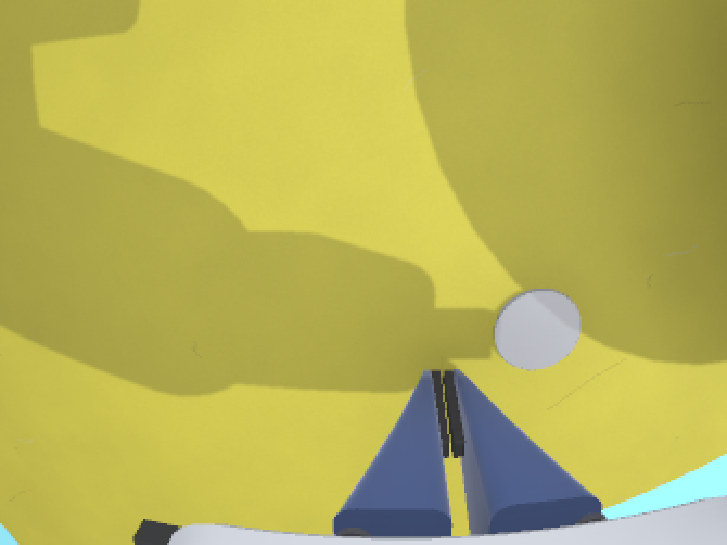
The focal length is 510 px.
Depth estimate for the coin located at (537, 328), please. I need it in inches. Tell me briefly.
The depth of the coin located at (537, 328) is 5 in.
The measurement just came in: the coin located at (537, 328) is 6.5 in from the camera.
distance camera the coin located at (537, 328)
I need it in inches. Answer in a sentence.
The depth at the coin located at (537, 328) is 6.5 in.
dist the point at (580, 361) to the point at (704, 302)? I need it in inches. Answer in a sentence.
From the point at (580, 361) to the point at (704, 302) it is 2 in.
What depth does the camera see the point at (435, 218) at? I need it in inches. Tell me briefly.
The depth of the point at (435, 218) is 6.2 in.
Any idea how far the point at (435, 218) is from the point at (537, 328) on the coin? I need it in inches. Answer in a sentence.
The Euclidean distance from the point at (537, 328) on the coin to the point at (435, 218) measures 2 in.
